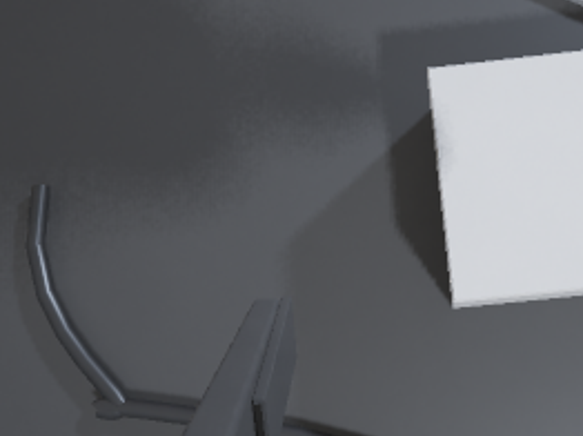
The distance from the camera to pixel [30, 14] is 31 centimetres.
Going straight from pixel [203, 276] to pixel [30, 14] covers 14 centimetres.
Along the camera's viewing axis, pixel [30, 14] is 31 centimetres out.
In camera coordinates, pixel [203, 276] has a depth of 27 centimetres.
